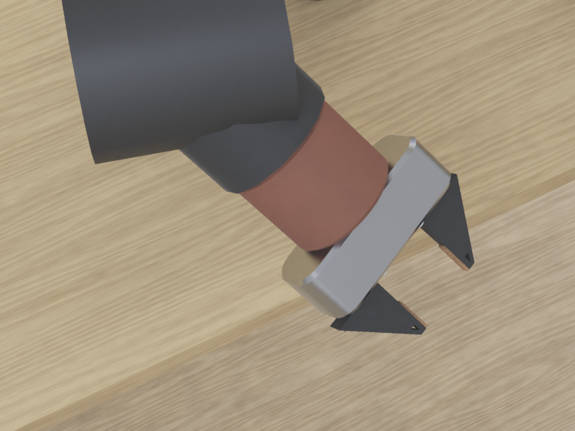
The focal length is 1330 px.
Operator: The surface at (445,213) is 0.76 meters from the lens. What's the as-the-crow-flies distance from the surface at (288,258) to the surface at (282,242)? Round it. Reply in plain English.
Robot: I get 0.15 meters.
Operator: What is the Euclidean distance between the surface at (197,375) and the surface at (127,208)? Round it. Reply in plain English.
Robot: It comes to 0.92 meters.
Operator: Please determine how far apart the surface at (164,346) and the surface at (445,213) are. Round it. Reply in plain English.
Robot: It comes to 0.22 meters.
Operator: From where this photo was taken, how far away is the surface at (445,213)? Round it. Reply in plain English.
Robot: The depth is 0.76 meters.
